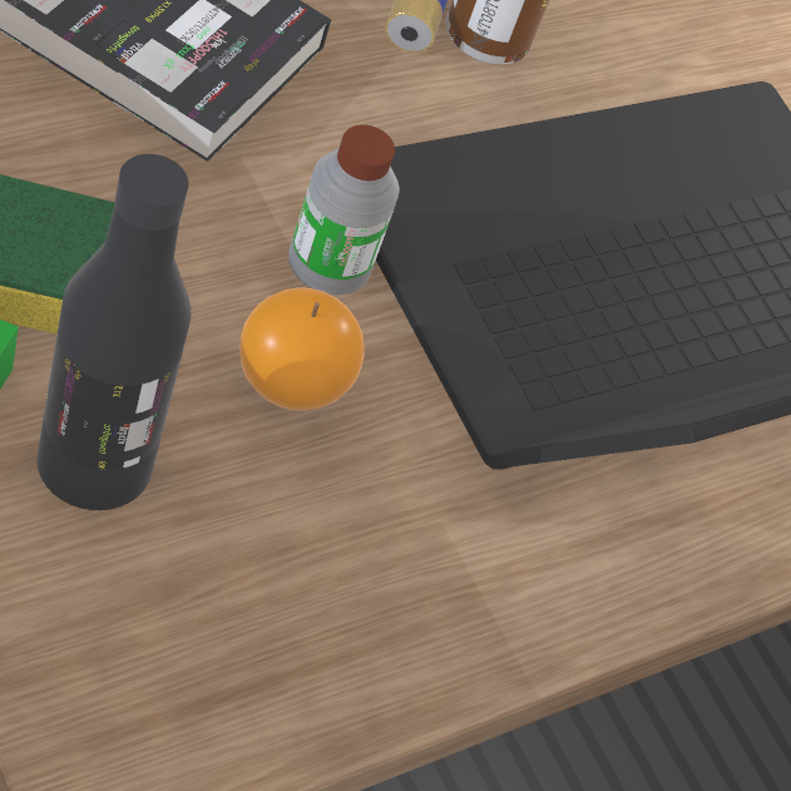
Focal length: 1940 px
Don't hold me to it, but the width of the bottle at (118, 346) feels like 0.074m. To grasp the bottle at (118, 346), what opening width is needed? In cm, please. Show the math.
Distance from the camera ≈ 91.8 cm
Endpoints: (61, 317), (183, 347)
Apparent span = √((183 − 61)² + (347 − 317)²) = 126 px
True span = distance from the camera × apparent span / focal length = 91.8 × 126 / 1940 = 6.0 cm
